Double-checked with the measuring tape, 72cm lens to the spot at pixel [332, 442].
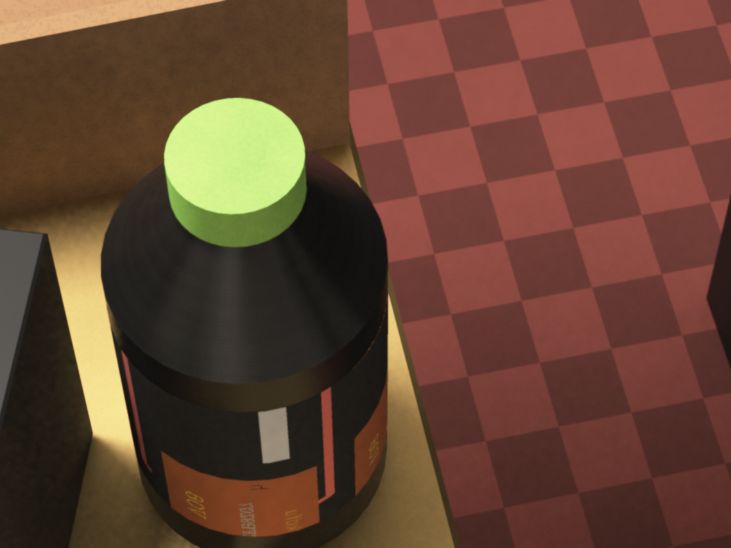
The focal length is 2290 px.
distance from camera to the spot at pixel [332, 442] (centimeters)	72
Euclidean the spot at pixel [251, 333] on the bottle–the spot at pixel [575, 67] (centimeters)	171.9
